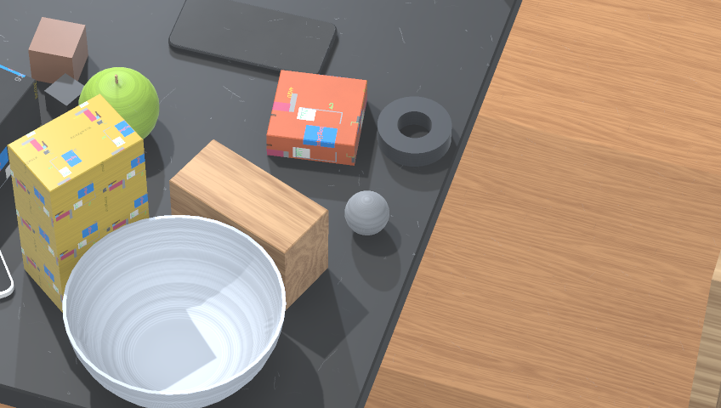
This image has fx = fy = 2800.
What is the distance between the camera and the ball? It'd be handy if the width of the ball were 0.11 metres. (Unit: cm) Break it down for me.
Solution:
Actual span ≈ 3.8 cm
Edges: (345, 212), (388, 212)
Apparent span = 388 − 345 = 43 px
Depth = focal length × actual span ÷ apparent span = 2800 × 3.8 ÷ 43 = 247.4 cm
